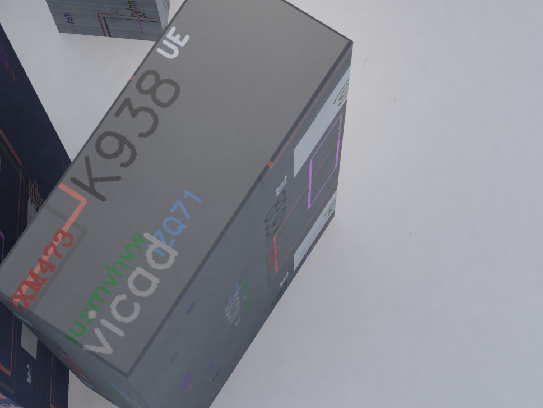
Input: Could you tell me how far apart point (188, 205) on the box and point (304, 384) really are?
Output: 0.179 m.
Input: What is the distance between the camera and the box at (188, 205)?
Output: 0.357 m.
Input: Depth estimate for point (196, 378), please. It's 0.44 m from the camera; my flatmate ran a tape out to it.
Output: 0.44 m.
